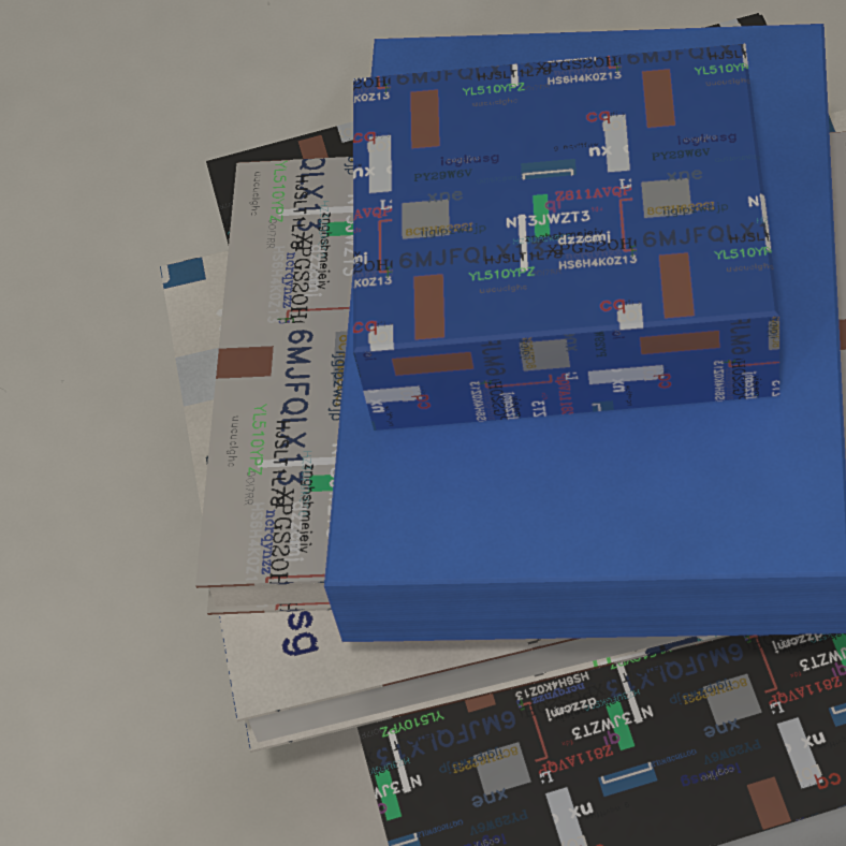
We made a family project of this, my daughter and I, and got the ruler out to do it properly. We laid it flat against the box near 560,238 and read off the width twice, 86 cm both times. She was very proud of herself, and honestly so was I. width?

That 86 cm doesn't fit this picture. I'd estimate 86 millimetres.

